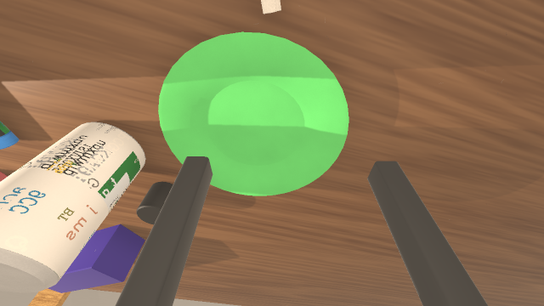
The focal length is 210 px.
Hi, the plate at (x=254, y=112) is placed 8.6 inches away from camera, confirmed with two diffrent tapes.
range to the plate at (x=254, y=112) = 8.6 inches
